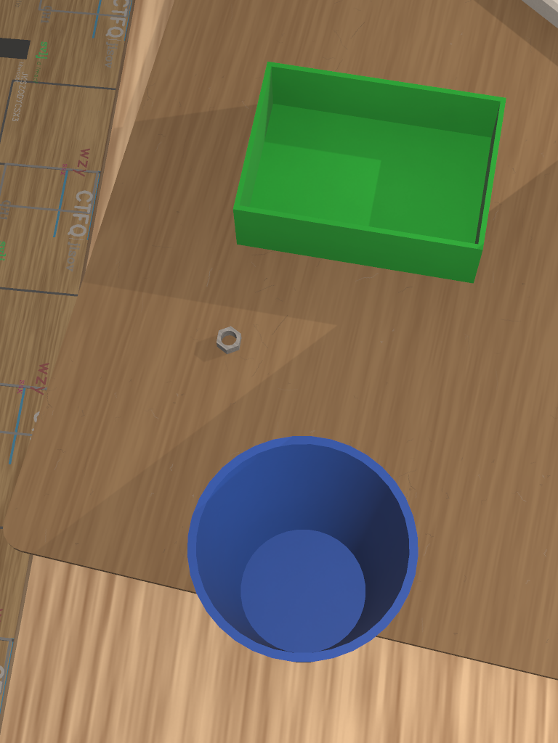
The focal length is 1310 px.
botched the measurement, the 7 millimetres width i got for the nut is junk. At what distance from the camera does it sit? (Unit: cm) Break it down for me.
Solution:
True size ~ 1.0 cm
Opposite edges: (216, 340), (240, 340)
Size in the image = 240 - 216 = 24 px
Distance = focal length * true size / size in the image = 1310 * 1.0 / 24 = 54.6 cm
